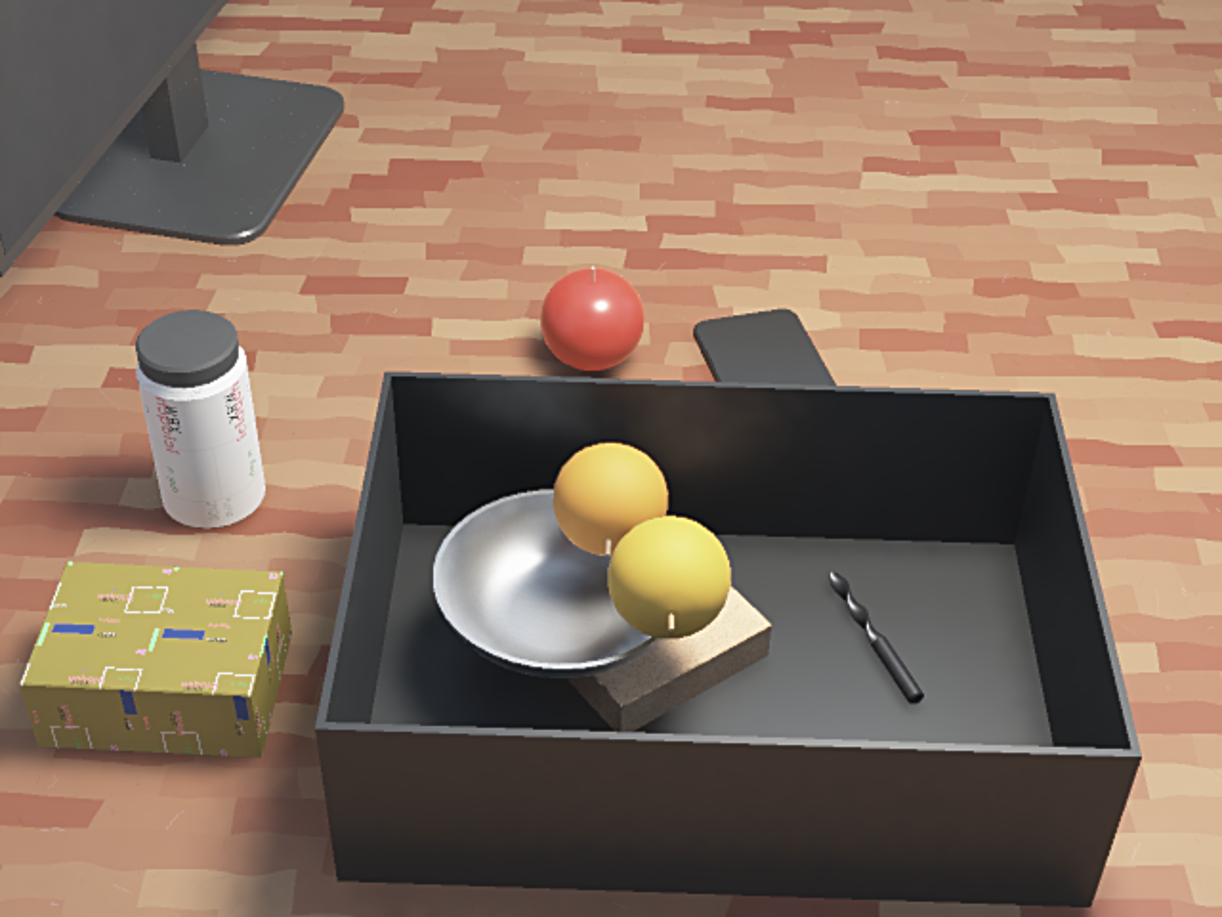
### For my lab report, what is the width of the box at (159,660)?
Probably around 131 millimetres.

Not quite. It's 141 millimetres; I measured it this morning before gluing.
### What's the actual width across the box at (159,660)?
141 millimetres wide.

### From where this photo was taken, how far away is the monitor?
1477 millimetres from the camera.

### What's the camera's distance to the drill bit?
1092 millimetres from the camera.

